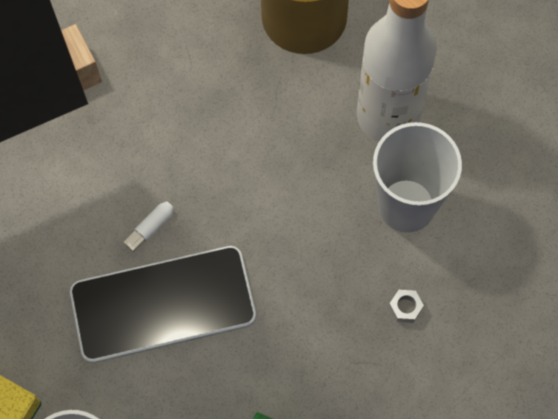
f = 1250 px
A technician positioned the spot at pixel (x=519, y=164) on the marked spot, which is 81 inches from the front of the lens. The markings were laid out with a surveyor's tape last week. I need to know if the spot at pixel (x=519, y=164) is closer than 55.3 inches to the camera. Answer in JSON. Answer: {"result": false}
